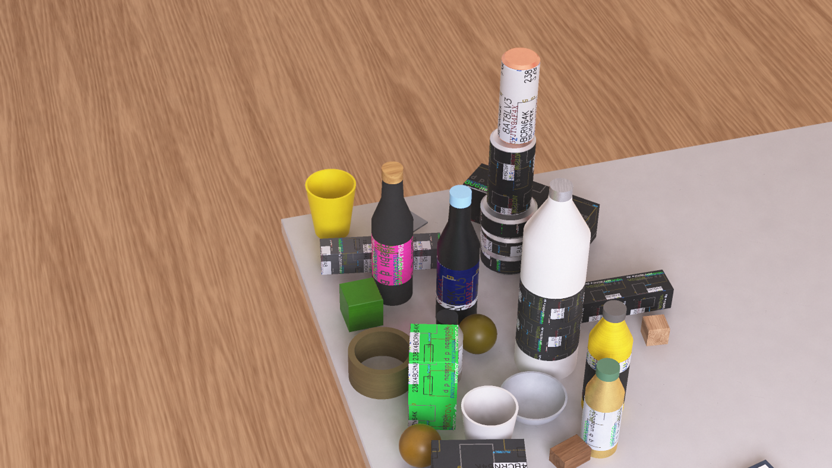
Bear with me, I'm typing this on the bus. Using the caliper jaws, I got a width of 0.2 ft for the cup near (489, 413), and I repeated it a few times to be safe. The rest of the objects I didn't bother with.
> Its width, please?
0.2 ft.
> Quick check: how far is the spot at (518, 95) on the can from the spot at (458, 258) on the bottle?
0.7 ft.
